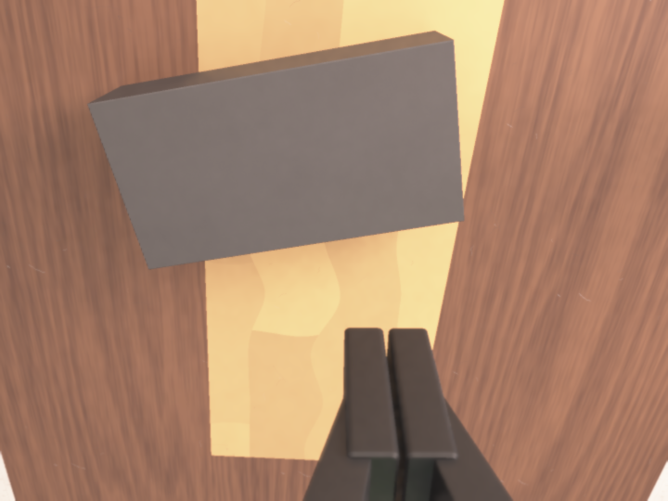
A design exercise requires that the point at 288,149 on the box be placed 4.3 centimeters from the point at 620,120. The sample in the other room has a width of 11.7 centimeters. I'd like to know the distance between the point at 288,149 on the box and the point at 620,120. Roughly 24.7 centimeters.
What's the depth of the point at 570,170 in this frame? Roughly 40.7 centimeters.
